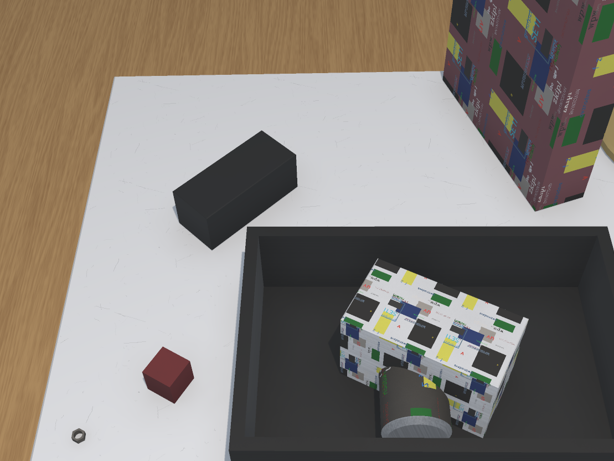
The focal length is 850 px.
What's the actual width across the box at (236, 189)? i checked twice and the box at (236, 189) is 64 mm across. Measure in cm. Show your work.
Real span = 6.4 cm (from the question)
There's nothing to calculate: the width is 6.4 cm.
